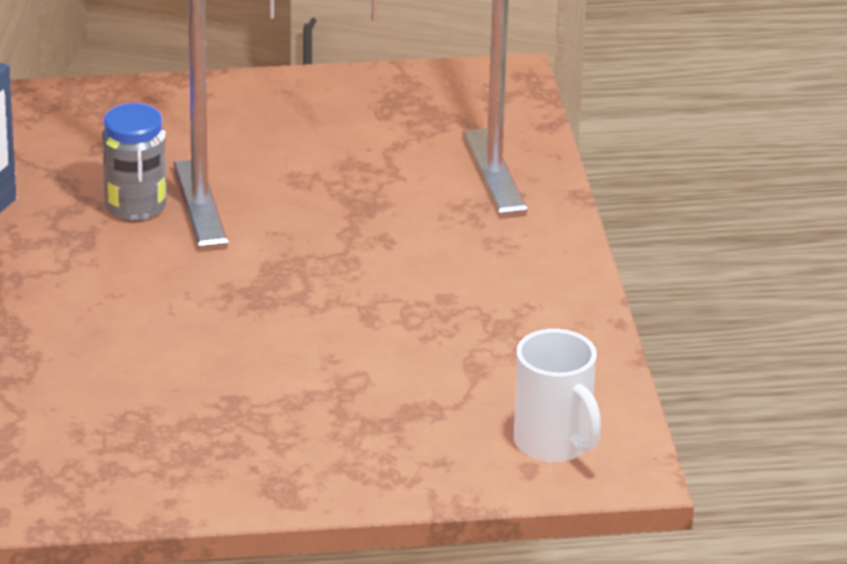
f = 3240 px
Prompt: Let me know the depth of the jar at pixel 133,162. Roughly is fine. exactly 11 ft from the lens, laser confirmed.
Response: 11 ft.

